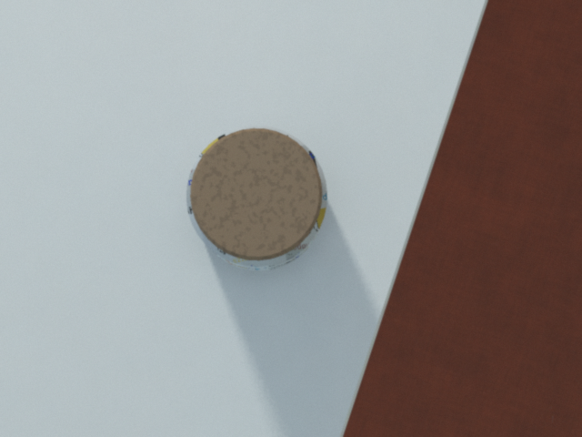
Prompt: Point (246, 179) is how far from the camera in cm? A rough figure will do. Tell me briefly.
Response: It's 103cm away.

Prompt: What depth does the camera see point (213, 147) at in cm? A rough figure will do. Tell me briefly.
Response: Roughly 103cm from the viewpoint.

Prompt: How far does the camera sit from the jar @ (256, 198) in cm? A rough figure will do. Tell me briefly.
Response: 103cm, roughly.

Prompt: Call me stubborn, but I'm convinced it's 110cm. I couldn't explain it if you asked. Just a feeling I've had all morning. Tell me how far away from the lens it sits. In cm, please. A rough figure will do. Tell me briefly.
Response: Roughly 103cm from the viewpoint.

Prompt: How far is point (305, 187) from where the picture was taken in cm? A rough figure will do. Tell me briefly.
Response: 103cm.

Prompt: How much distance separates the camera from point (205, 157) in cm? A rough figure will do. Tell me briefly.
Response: Point (205, 157) sits about 103cm away.

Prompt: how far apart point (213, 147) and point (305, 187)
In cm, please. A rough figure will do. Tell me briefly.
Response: 6cm

